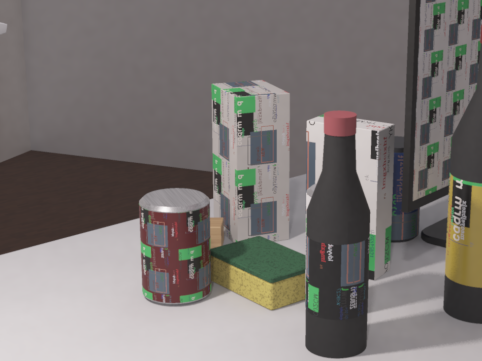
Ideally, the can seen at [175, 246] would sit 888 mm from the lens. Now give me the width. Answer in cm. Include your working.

Distance ≈ 111.2 cm
Edge pixels: (141, 247), (210, 246)
Apparent size = √((210 - 141)² + (247 - 246)²) = 69 px
Focal length ≈ 1060 px
True size = distance · apparent size / focal length = 111.2 · 69 / 1060 = 7.2 cm
